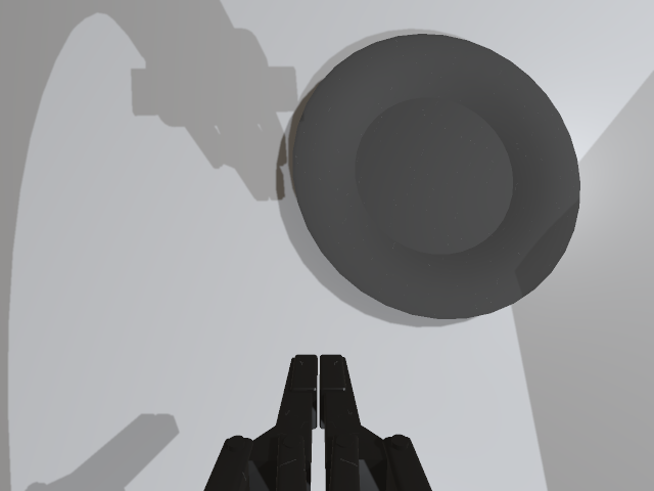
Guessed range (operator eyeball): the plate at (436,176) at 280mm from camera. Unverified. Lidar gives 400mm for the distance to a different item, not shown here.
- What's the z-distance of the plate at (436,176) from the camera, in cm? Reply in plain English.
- It's roughly 29.7 centimeters from the lens.
